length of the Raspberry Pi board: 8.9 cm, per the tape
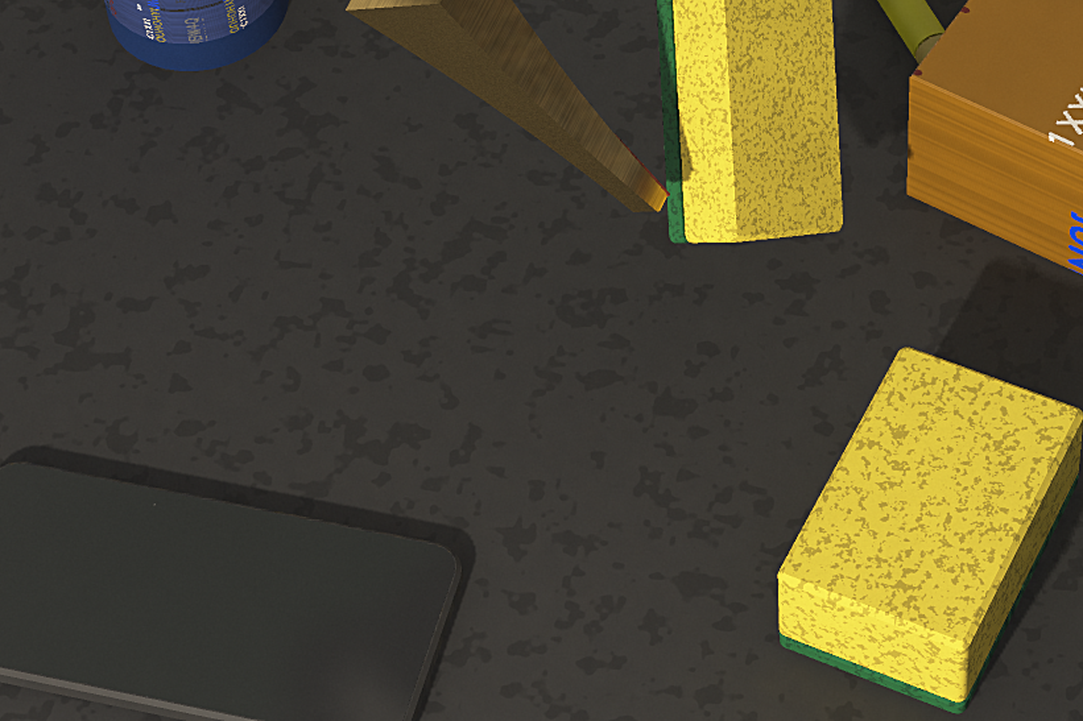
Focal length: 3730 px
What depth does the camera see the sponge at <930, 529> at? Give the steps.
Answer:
True span ≈ 10.4 cm
Endpoints: (855, 674), (1000, 381)
Apparent span = sqrt((1000 - 855)^2 + (674 - 381)^2) = 327 px
Depth = focal length * true span / apparent span = 3730 * 10.4 / 327 = 118.6 cm
